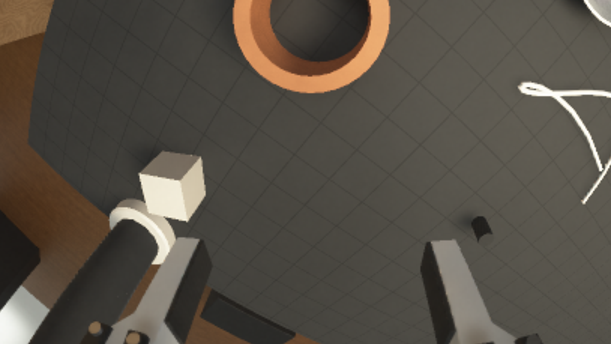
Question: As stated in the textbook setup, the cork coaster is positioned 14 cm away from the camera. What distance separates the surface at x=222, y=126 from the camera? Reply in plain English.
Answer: I'd say 28 cm.

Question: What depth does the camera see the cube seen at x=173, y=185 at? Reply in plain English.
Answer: Its depth is about 27 cm.

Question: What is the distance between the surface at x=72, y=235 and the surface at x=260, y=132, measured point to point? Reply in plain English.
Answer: 244 cm

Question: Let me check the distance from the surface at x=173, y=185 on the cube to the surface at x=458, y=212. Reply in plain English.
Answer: 27 cm or so.

